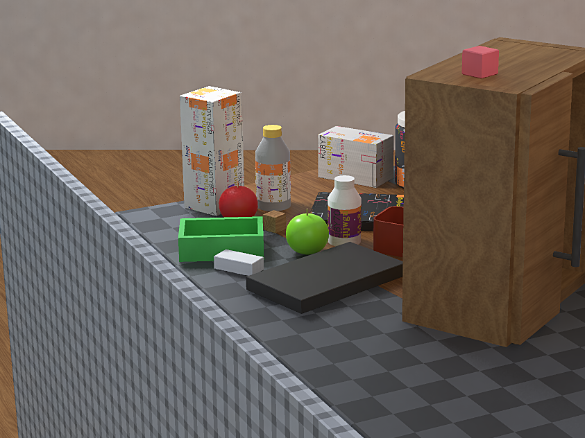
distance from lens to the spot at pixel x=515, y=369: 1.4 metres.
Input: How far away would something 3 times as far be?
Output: 4.2 metres
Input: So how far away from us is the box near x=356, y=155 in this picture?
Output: 1.9 metres
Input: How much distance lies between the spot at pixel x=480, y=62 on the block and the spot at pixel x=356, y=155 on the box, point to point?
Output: 0.5 metres
